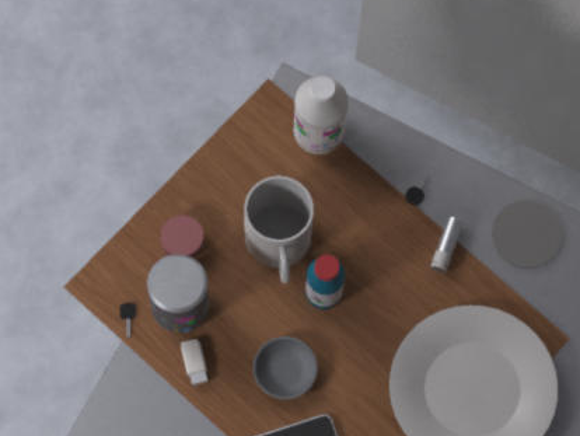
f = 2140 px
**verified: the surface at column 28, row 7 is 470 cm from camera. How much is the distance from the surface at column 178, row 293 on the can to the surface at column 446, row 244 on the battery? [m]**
approximately 0.48 m

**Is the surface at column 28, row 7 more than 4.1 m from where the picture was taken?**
yes

